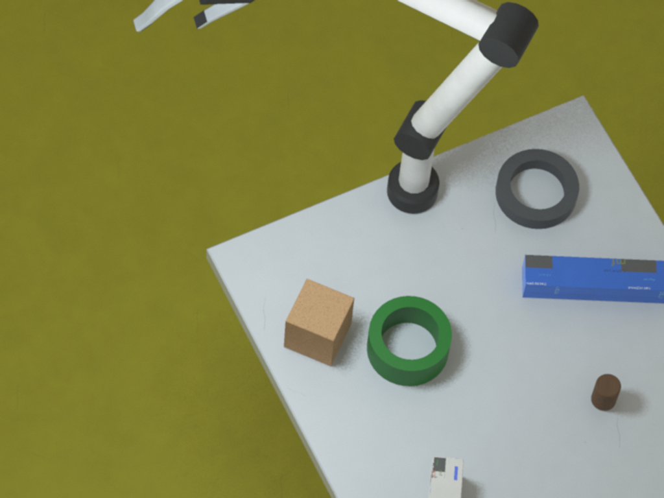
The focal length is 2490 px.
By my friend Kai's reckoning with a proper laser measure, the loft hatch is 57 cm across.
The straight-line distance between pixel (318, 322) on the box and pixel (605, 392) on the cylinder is 38 cm.
